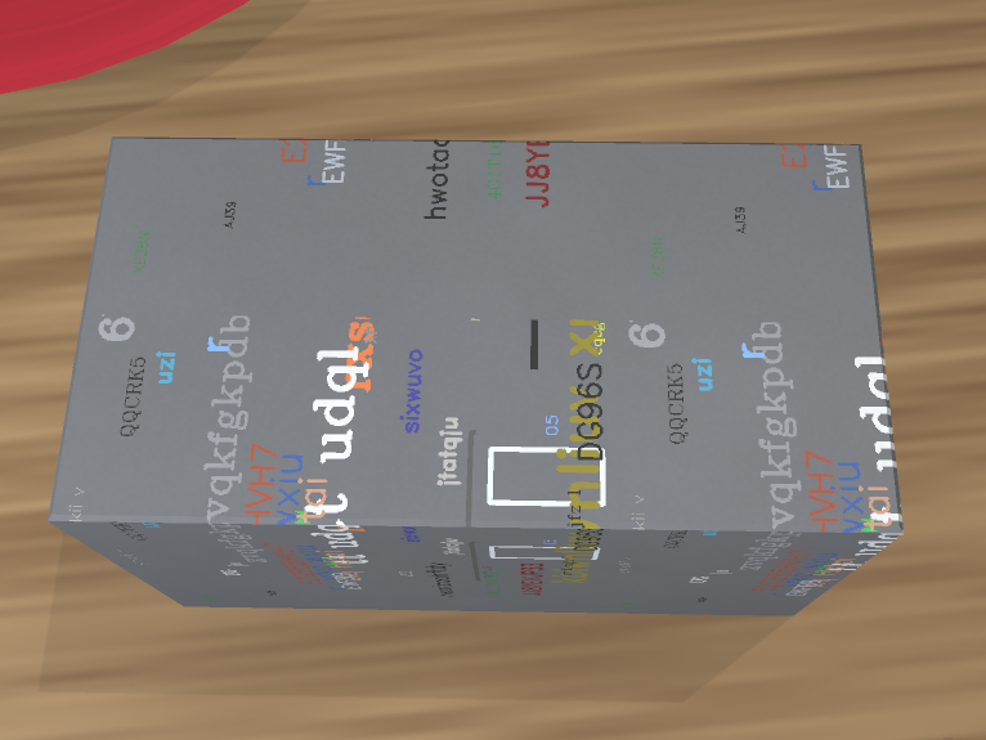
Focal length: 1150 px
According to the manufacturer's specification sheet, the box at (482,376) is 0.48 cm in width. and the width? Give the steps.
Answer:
0.48 cm can't be right, so I'll go by the picture.
Depth ≈ 17.0 cm
Edges: (72, 372), (886, 380)
Apparent span = √((886 − 72)² + (380 − 372)²) = 814 px
Real span = depth × apparent span ÷ focal length = 17.0 × 814 ÷ 1150 = 12.0 cm
